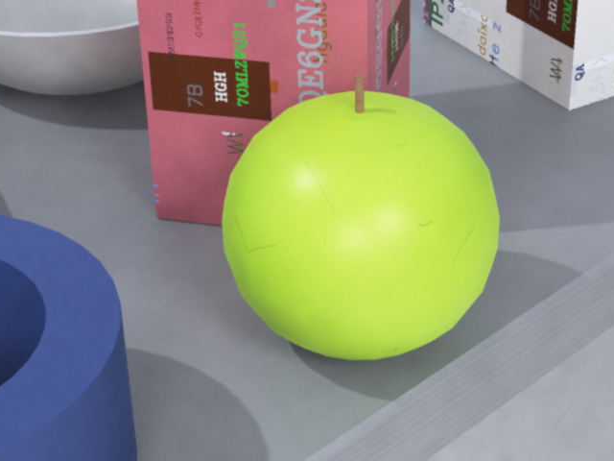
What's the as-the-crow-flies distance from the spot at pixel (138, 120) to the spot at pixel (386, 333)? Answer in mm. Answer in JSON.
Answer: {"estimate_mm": 192}
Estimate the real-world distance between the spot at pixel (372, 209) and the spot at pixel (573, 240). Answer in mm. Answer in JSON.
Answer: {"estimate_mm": 117}
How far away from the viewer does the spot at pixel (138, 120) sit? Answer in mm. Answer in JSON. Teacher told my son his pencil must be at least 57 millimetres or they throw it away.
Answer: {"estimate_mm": 537}
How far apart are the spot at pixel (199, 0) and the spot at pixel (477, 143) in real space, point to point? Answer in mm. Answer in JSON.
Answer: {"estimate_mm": 133}
